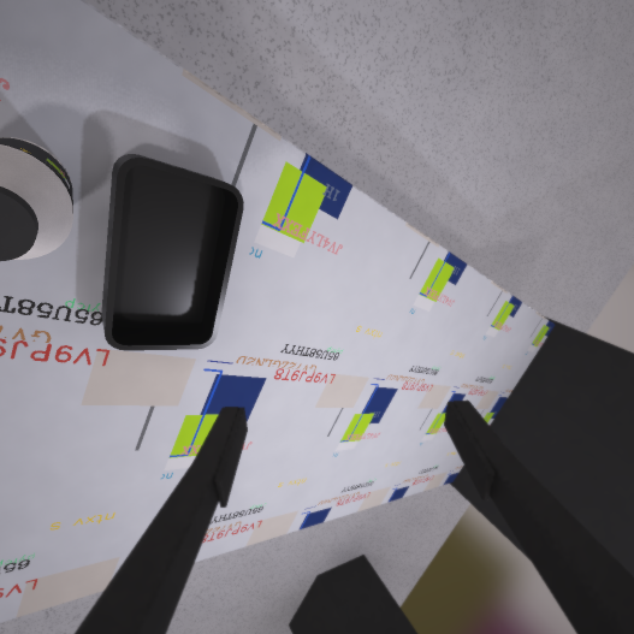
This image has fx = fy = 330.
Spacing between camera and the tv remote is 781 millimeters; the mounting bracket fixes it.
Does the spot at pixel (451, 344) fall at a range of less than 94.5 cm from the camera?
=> yes
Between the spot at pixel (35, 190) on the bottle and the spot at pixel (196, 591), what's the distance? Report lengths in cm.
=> 217.1 cm
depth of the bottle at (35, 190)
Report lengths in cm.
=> 16.3 cm
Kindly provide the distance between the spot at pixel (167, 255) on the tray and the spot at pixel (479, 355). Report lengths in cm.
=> 75.1 cm
